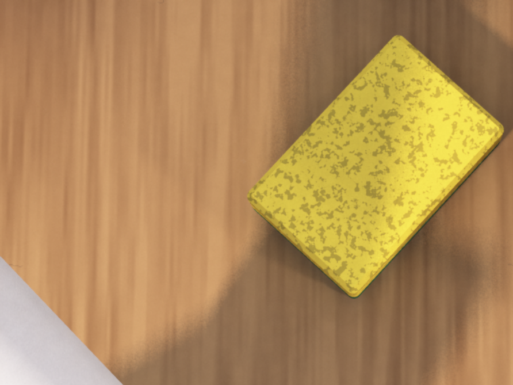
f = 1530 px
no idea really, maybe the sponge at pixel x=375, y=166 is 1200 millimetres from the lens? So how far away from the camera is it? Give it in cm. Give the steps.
Physical size ≈ 8.8 cm
Edges: (298, 250), (453, 81)
Size in pixels = √((453 − 298)² + (250 − 81)²) = 229 px
Distance from the camera = focal length × physical size / size in pixels = 1530 × 8.8 / 229 = 58.8 cm
